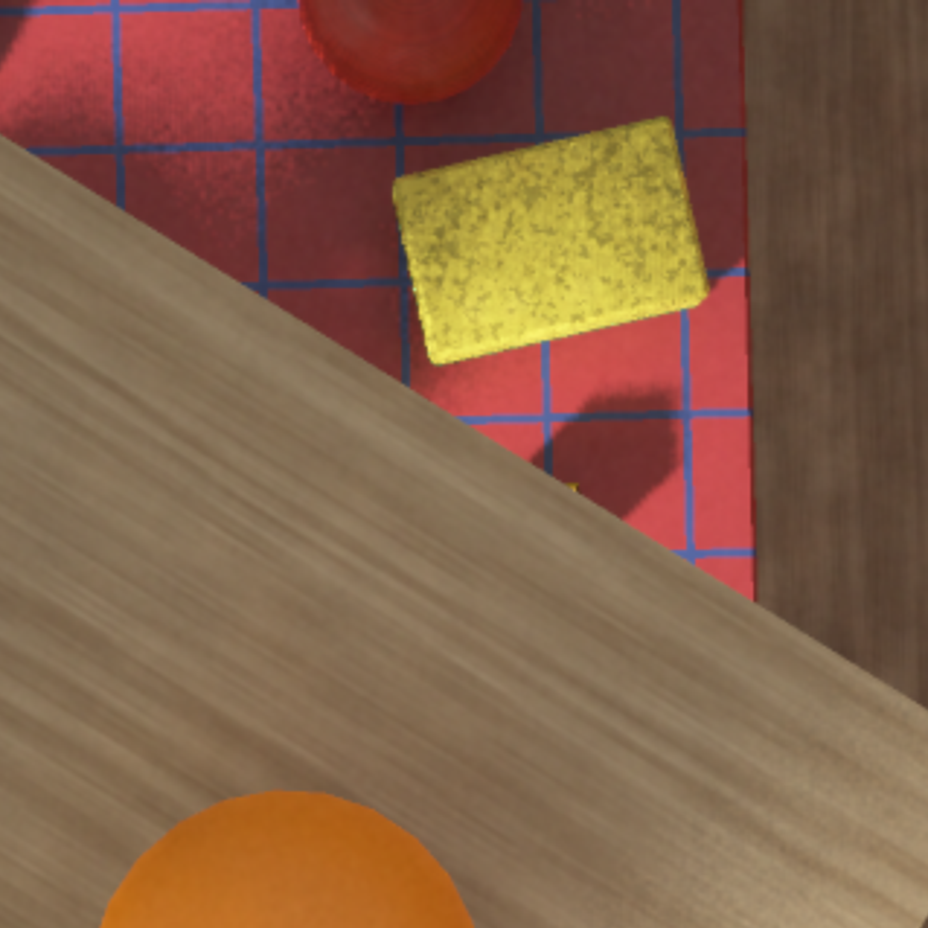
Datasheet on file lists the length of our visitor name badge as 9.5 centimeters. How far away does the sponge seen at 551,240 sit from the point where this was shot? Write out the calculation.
Actual span ≈ 9.6 cm
Edge pixels: (412, 273), (690, 209)
Apparent span = √((690 − 412)² + (273 − 209)²) = 285 px
Focal length ≈ 3310 px
Depth = focal length × actual span ÷ apparent span = 3310 × 9.6 ÷ 285 = 111.5 cm
